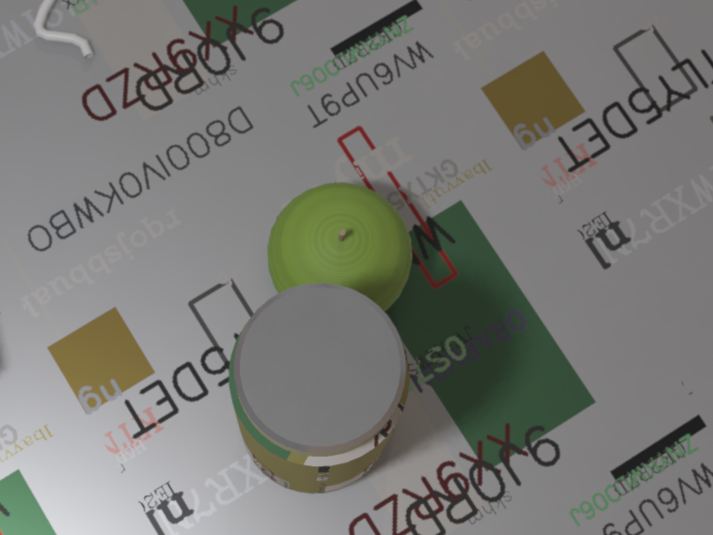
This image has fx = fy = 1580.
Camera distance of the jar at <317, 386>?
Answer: 0.525 m
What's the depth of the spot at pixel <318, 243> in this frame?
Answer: 0.625 m
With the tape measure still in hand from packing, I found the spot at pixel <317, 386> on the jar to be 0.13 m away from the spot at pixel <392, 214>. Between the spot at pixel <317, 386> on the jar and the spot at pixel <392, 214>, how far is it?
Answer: 0.13 m
